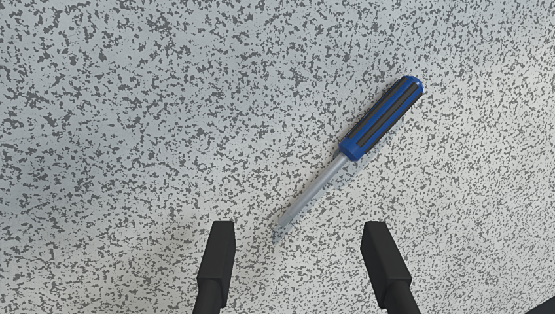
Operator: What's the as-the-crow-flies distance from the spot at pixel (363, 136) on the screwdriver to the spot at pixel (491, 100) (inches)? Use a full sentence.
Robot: From the spot at pixel (363, 136) on the screwdriver to the spot at pixel (491, 100) it is 5.1in.
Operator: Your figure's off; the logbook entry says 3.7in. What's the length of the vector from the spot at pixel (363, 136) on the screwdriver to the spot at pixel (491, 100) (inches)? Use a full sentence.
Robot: Measured in 3D, the distance from the spot at pixel (363, 136) on the screwdriver to the spot at pixel (491, 100) is 3.7in.
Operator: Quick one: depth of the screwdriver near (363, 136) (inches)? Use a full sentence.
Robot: The screwdriver near (363, 136) sits 5.6in from the camera.
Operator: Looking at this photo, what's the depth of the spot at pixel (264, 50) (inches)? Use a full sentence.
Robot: The camera depth at the spot at pixel (264, 50) is 5.1in.
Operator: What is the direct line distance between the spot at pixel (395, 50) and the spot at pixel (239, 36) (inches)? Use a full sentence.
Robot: A straight line from the spot at pixel (395, 50) to the spot at pixel (239, 36) would be 3.1in long.
